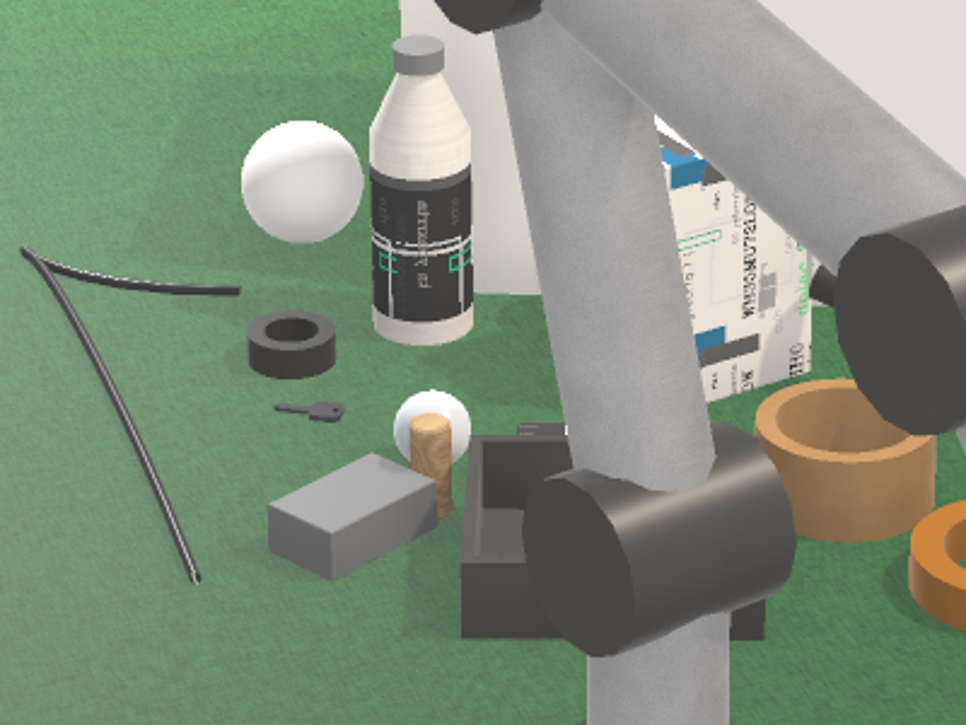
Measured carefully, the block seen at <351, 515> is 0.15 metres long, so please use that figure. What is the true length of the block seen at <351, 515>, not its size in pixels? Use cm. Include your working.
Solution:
Physical size ≈ 15.0 cm, as given
So the length is 15.0 cm.
